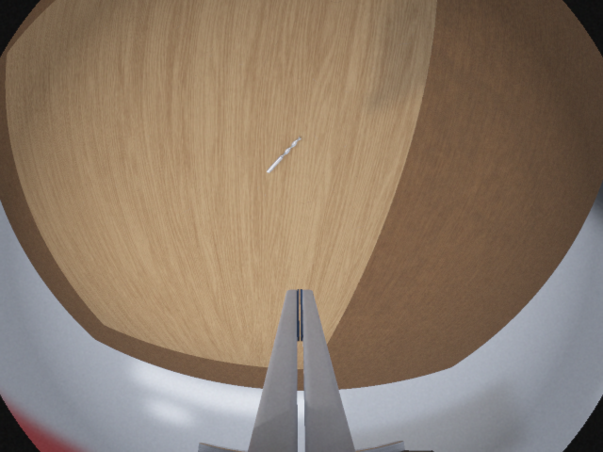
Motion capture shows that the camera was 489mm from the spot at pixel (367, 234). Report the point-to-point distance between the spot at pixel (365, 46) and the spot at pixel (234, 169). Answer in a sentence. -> The spot at pixel (365, 46) and the spot at pixel (234, 169) are 332mm apart.
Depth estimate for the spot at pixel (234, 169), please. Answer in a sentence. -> The distance between the lens and the spot at pixel (234, 169) is 393mm.
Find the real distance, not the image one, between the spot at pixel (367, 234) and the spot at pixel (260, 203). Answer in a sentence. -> Measured point to point, the spot at pixel (367, 234) and the spot at pixel (260, 203) are 255mm apart.
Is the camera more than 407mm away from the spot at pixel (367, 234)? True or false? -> True.
